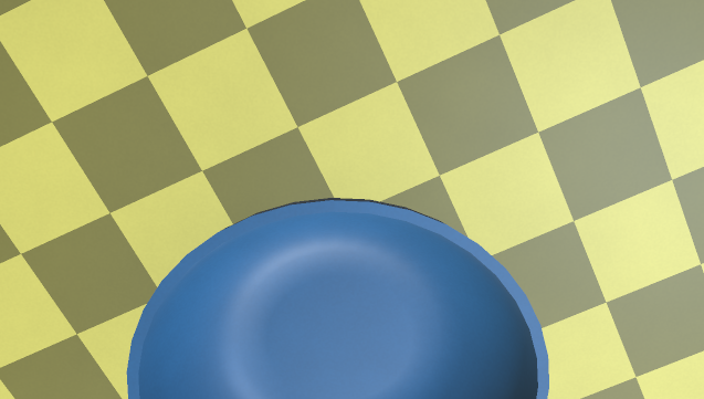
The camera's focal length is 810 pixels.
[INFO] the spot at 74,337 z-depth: 24 cm
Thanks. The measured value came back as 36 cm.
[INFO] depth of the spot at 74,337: 36 cm
